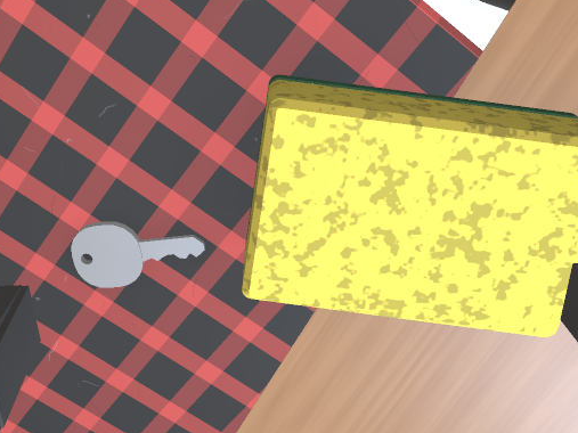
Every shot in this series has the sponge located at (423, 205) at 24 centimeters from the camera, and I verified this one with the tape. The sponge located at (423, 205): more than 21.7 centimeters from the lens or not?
yes
